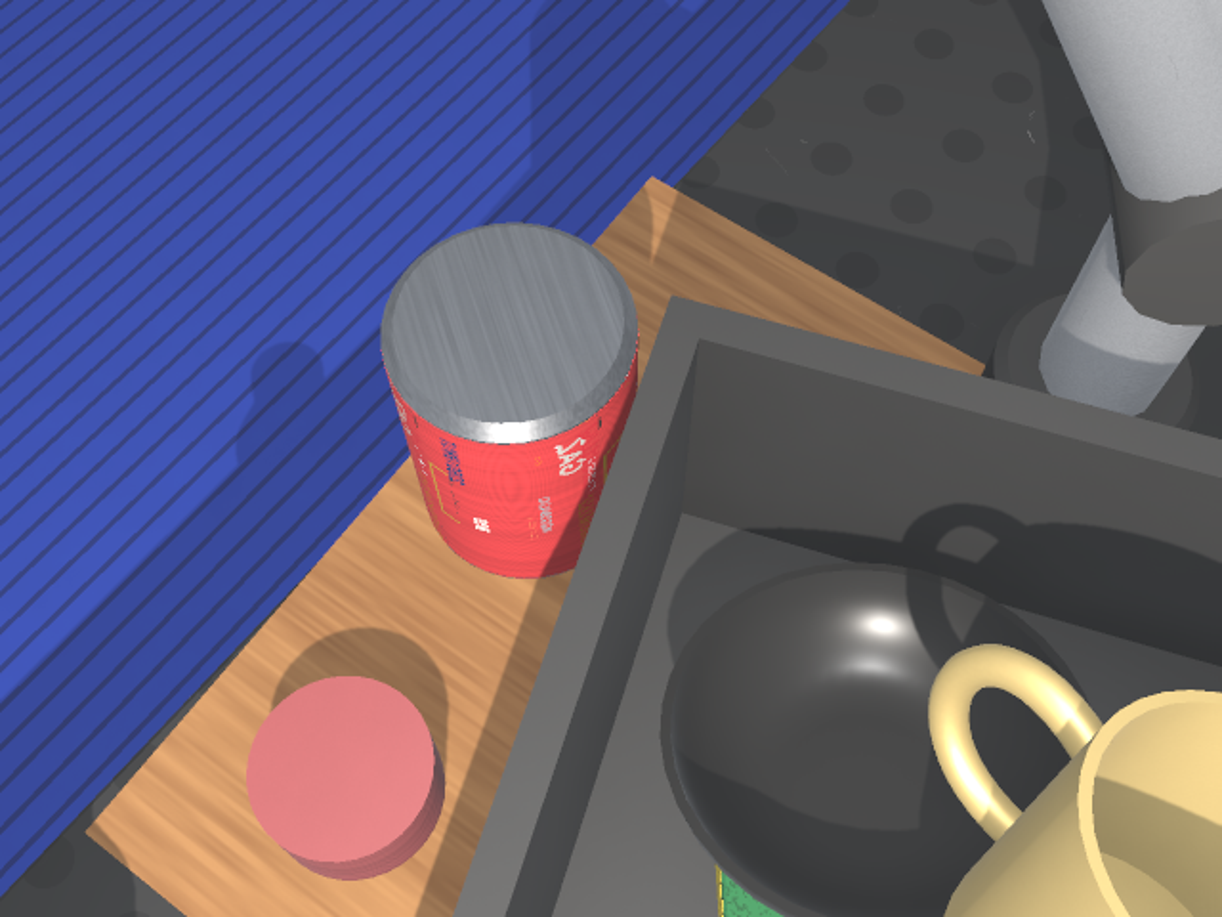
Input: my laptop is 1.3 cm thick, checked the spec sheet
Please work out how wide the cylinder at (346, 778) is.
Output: For the cylinder at (346, 778), the width is 6.2 cm.
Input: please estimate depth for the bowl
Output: The camera is separated from the bowl by 42.5 cm.
